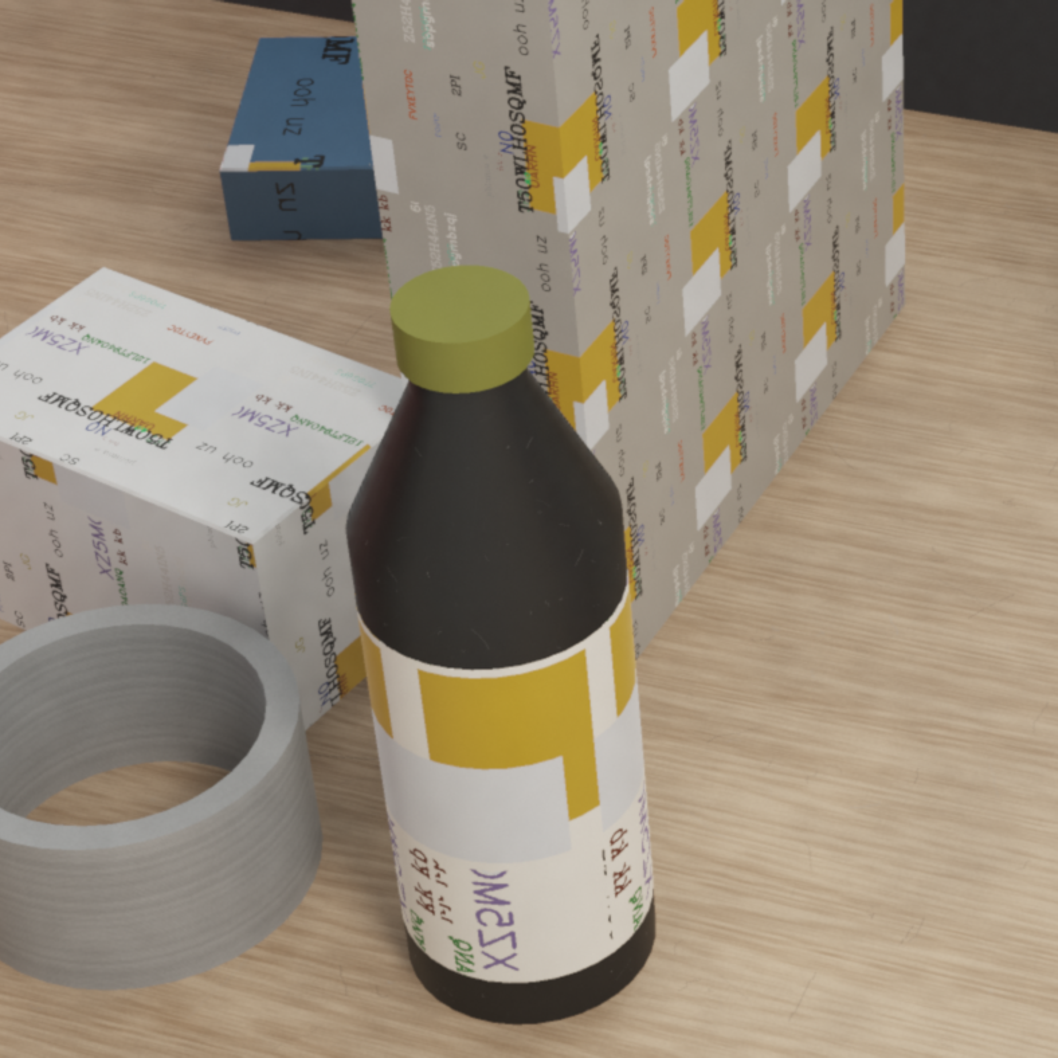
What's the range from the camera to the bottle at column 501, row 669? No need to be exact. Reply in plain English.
Close to 71 cm.
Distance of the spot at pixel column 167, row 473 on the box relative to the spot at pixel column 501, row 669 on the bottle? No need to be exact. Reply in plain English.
Roughly 17 cm in a straight line.
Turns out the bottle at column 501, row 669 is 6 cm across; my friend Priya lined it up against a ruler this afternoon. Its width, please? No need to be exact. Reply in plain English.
You said it's 6 cm.
